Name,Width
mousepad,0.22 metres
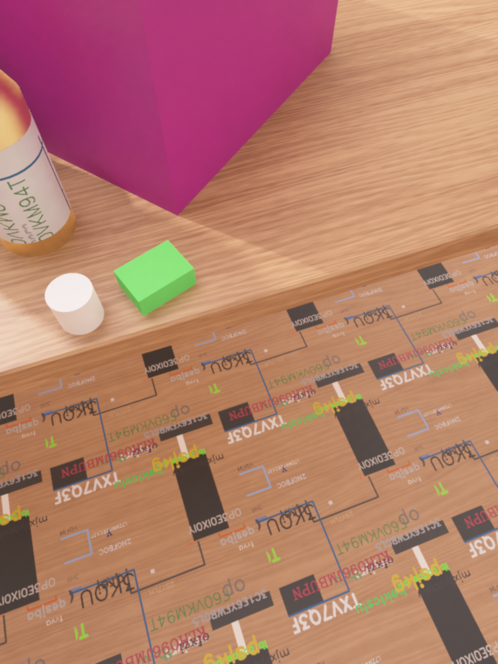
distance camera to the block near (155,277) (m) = 0.329
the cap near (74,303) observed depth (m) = 0.305
